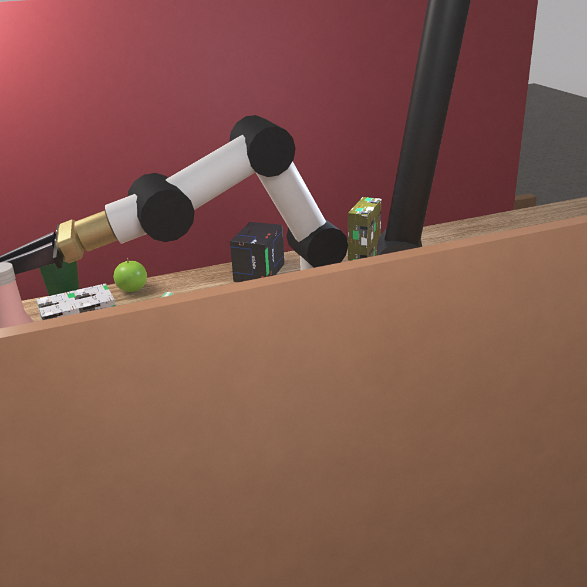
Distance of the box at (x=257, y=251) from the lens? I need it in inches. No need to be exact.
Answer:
about 55 inches
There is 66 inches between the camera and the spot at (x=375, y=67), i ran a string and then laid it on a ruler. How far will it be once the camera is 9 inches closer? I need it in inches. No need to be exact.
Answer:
57 inches
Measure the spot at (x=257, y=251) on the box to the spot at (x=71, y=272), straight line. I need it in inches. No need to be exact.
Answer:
about 13 inches
